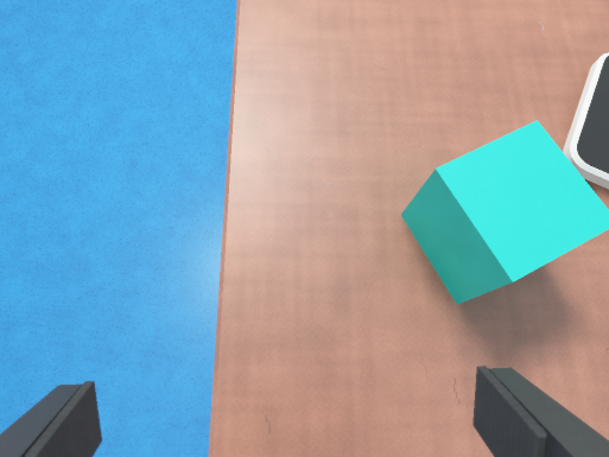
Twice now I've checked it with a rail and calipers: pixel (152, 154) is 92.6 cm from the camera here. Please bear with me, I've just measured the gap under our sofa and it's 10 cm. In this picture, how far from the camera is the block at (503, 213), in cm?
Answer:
10.4 cm.
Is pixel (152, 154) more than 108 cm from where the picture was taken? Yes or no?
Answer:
No.
